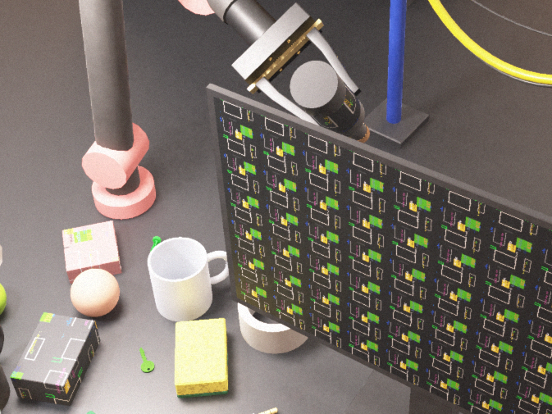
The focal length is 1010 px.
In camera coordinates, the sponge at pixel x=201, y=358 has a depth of 1.3 meters.
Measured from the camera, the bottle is 1.2 meters away.
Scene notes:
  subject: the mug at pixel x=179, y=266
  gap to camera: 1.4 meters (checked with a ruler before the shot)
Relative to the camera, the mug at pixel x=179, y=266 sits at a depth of 1.4 meters.
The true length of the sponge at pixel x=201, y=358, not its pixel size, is 0.1 meters.
